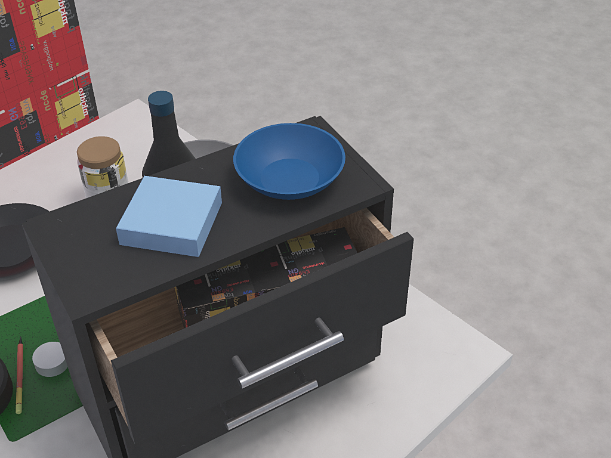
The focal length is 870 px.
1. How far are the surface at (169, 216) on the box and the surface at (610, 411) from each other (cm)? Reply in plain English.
Approximately 150.7 centimeters.
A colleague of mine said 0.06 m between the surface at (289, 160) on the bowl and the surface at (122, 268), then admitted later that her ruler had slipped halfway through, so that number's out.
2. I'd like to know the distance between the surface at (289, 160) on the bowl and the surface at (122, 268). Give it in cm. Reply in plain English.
Estimated: 23 centimeters.
